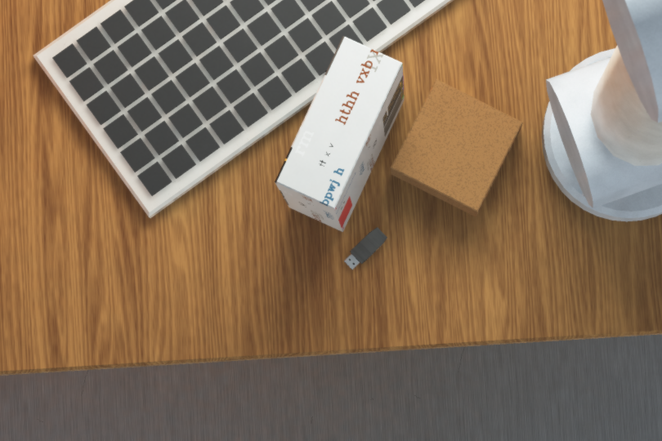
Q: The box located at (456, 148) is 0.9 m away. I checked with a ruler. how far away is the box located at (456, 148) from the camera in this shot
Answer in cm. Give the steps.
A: Depth ~ 90.0 cm (as stated)
There's nothing to calculate: the depth is 90.0 cm.
